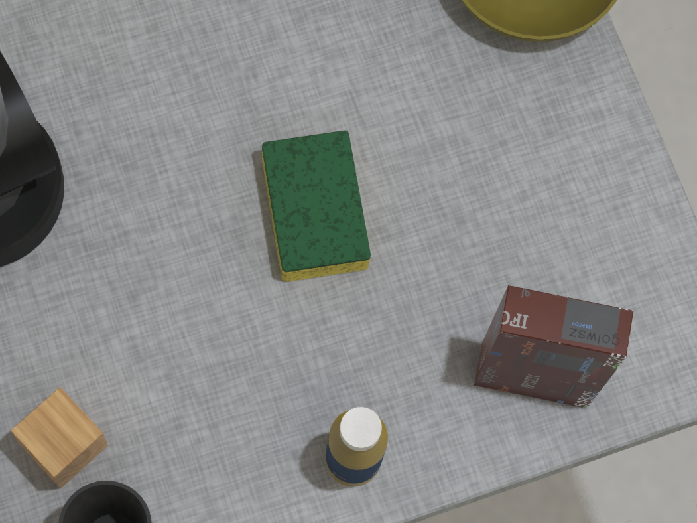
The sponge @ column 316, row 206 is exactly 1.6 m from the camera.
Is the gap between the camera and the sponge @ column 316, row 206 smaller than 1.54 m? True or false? False.
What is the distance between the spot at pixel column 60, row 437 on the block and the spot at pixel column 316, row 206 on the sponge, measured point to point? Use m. Approximately 0.29 m.
